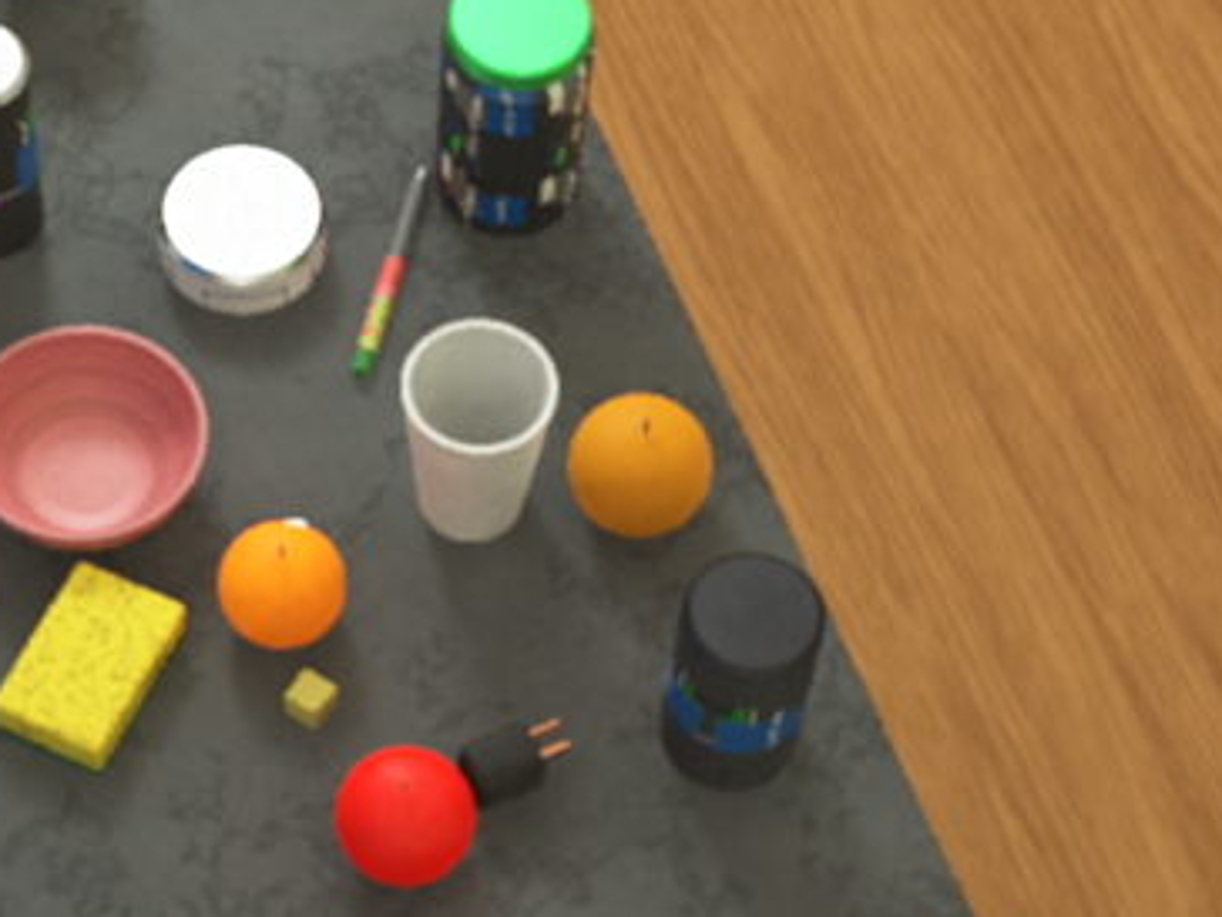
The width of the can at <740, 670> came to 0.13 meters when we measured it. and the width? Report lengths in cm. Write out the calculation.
Actual size = 13.0 cm (given)
There's nothing to calculate: the width is 13.0 cm.
